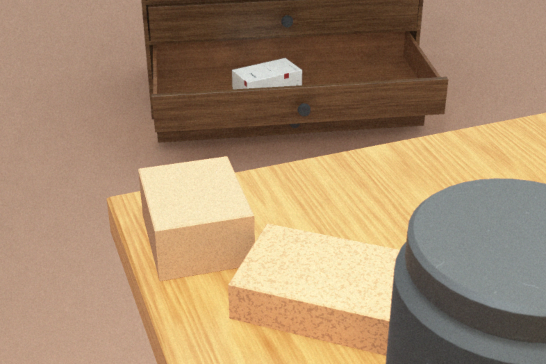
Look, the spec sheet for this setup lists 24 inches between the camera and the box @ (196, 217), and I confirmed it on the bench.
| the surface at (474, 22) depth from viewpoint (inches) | 137.8 |
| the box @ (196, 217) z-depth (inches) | 24 |
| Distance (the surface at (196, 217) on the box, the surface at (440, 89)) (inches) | 76.1 |
